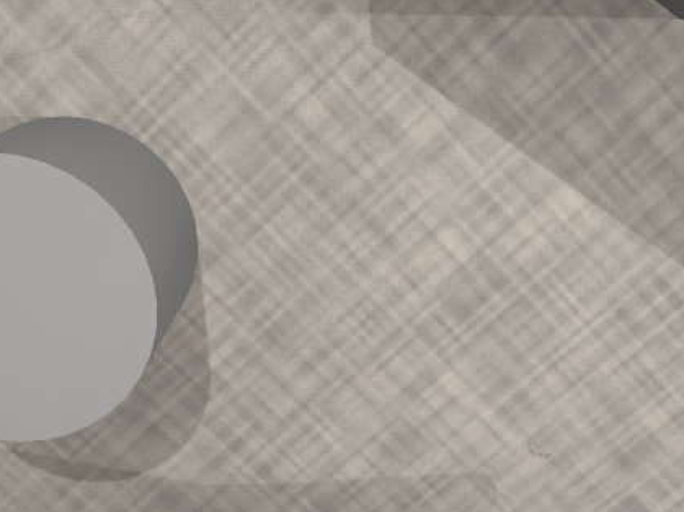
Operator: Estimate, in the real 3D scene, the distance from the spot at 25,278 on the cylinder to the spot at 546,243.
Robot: Approximately 7.1 cm
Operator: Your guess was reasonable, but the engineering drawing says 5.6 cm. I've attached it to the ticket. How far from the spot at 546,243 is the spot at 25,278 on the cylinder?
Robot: 5.6 cm
